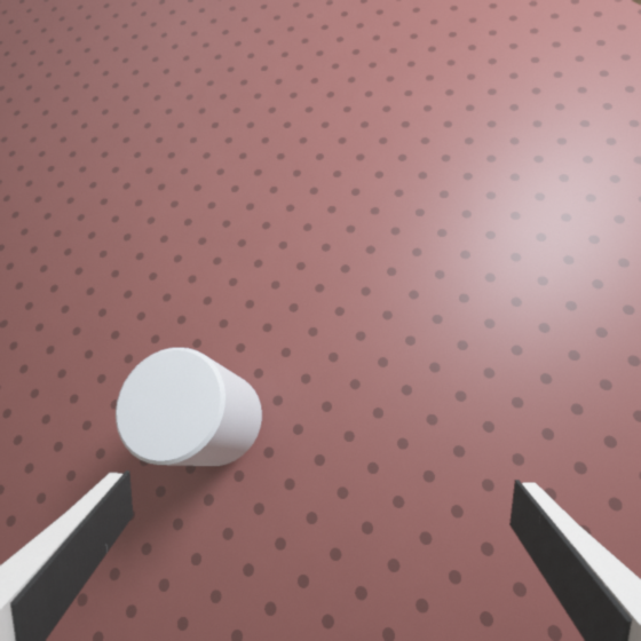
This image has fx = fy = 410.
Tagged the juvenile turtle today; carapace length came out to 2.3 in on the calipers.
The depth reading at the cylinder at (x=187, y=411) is 6.5 in.
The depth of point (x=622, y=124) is 9.5 in.
